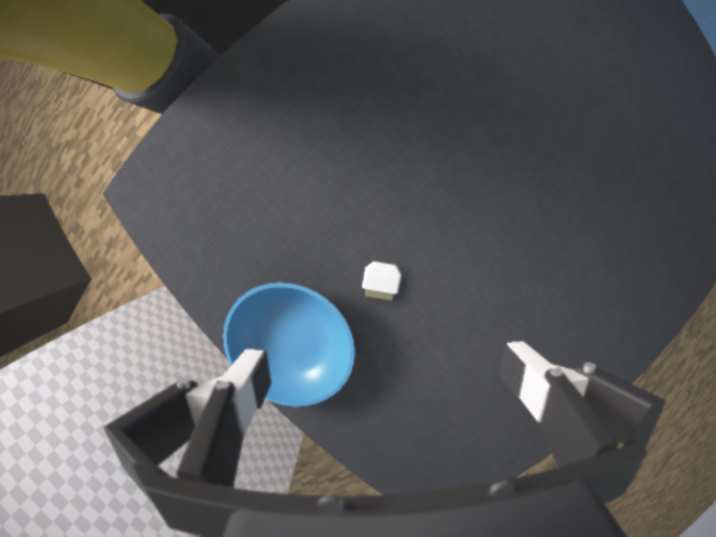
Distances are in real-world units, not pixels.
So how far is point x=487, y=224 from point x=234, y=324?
8.6 inches
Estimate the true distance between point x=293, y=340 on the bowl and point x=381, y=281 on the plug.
3.6 inches
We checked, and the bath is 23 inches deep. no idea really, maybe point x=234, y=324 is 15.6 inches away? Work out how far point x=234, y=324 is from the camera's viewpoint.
10 inches
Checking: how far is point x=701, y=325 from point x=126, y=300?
105.2 inches
